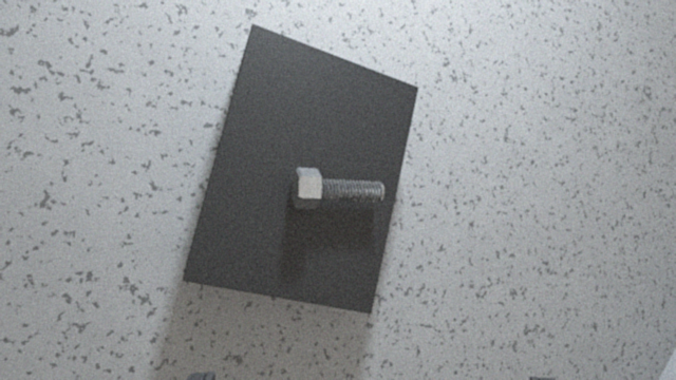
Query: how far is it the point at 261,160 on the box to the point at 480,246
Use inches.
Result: Approximately 12.1 in.
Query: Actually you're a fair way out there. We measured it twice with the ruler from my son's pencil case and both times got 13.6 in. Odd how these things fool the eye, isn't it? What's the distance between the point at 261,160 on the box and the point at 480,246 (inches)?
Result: 13.6 in.
